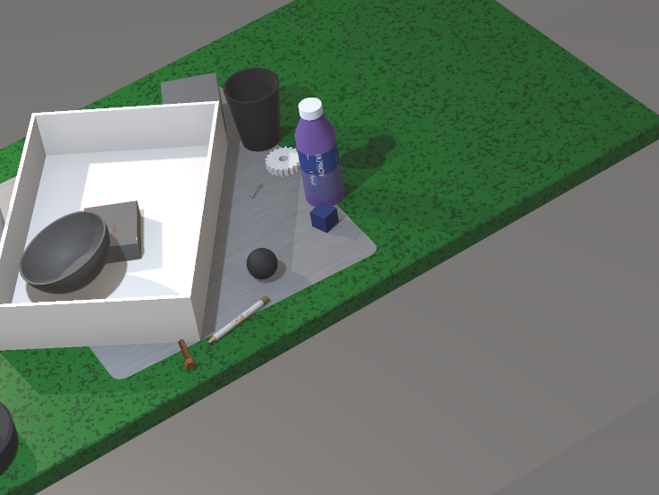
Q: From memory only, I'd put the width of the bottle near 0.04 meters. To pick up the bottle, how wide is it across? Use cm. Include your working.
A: Distance: about 283.9 cm
Edge pixels: (298, 155), (337, 148)
Apparent size = sqrt((337 - 298)^2 + (155 - 148)^2) = 40 px
Focal length: about 2210 px
True size = distance * apparent size / focal length = 283.9 * 40 / 2210 = 5.1 cm
